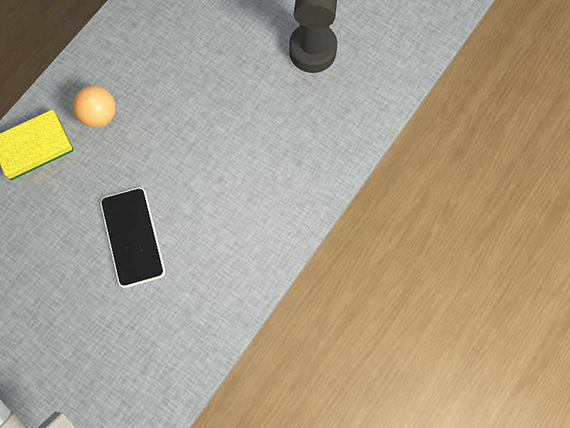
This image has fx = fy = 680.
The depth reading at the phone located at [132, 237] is 106.6 cm.
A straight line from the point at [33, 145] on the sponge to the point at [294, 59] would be 44.7 cm long.
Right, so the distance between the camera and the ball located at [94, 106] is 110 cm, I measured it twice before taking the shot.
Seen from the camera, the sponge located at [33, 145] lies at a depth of 112.3 cm.
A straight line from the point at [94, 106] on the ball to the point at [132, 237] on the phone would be 22 cm long.
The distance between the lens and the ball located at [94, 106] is 110 cm.
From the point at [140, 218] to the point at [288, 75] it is 35.5 cm.
